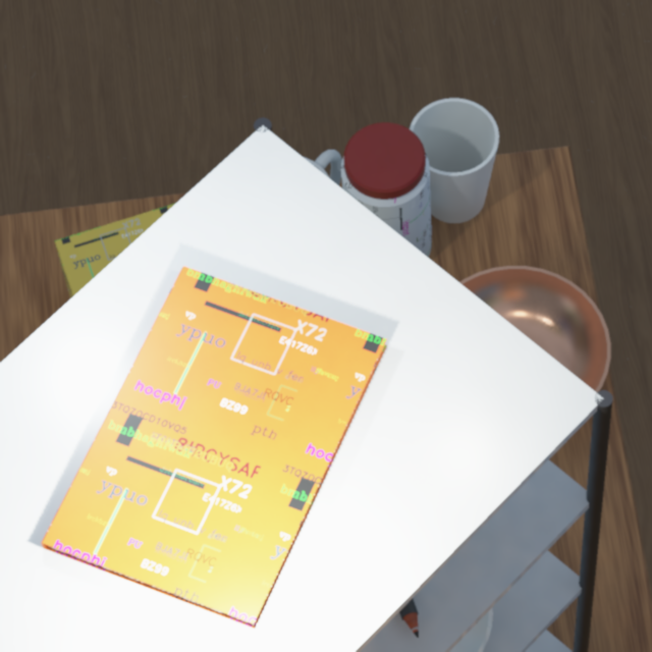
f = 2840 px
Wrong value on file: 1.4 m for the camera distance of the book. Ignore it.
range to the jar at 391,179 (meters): 2.29
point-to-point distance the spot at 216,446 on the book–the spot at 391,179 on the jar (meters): 0.53
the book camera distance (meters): 1.81
